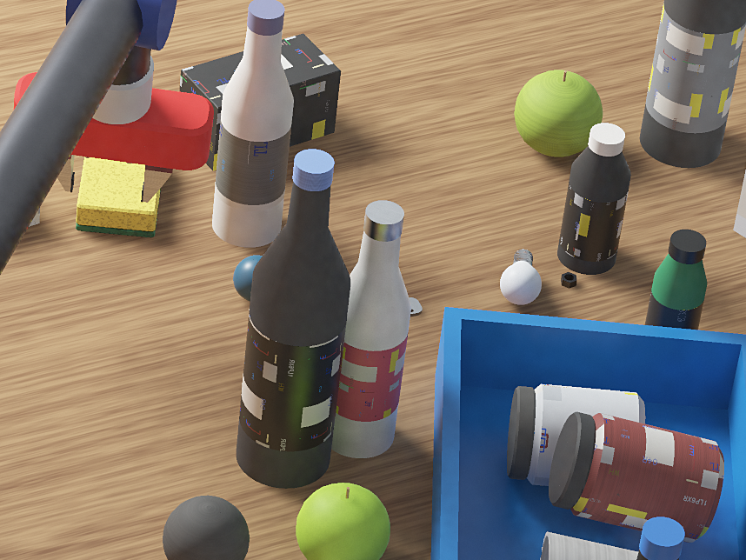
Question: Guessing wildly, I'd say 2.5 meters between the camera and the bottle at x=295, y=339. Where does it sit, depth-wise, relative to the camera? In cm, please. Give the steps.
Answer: Physical size ~ 7.5 cm
Opposite edges: (248, 313), (345, 323)
Size in the image = sqrt((345 - 248)**2 + (323 - 313)**2) = 98 px
Focal length ~ 3450 px
Depth = focal length * physical size / size in the image = 3450 * 7.5 / 98 = 264.0 cm
